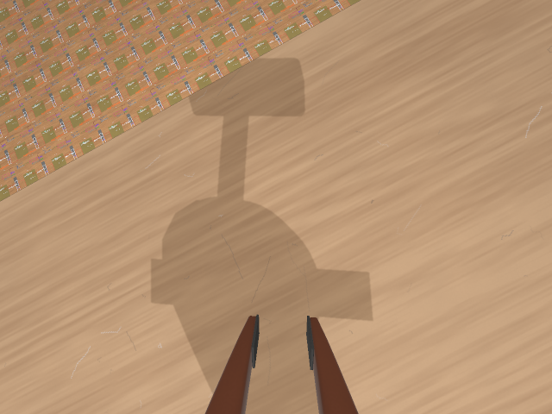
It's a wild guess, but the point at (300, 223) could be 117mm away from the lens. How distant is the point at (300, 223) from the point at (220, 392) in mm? 84
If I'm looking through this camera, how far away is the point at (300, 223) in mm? 134
